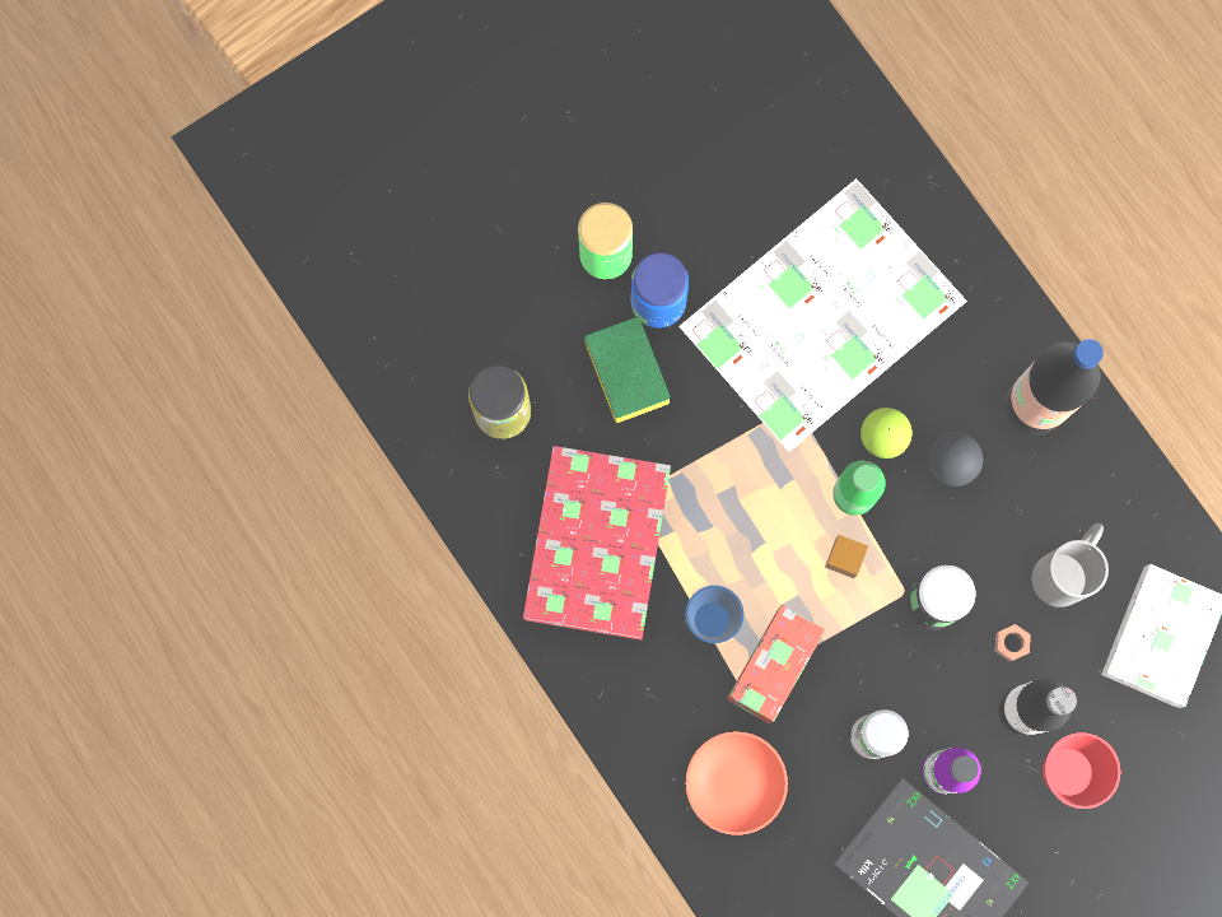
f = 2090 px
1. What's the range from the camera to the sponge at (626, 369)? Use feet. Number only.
8.5
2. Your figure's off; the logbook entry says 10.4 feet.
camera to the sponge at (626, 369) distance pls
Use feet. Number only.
10.4
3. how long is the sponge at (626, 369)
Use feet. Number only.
0.5
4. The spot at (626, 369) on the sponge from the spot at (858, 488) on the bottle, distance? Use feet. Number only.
1.3
